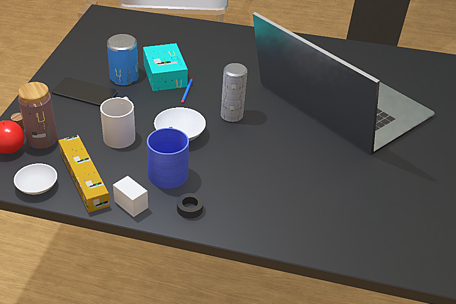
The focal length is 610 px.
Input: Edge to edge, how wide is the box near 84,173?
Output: 0.05 metres.
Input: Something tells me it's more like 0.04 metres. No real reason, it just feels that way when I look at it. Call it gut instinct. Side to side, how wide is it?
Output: 0.05 metres.
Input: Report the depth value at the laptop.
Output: 1.31 metres.
